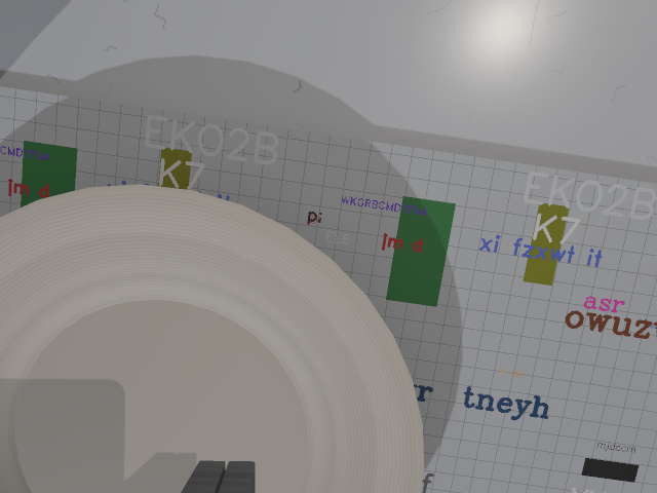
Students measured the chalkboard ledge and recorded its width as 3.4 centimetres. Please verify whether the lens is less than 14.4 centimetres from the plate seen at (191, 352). no
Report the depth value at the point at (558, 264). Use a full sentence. The camera is separated from the point at (558, 264) by 19.3 centimetres.
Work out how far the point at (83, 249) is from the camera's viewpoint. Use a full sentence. Seen from the camera, the point at (83, 249) lies at a depth of 18 centimetres.
